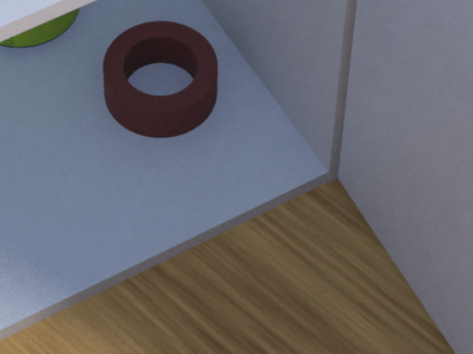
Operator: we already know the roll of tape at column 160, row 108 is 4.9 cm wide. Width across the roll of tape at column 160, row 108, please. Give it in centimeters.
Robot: 4.9 cm
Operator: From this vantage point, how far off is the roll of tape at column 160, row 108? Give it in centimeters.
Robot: approximately 88.7 cm
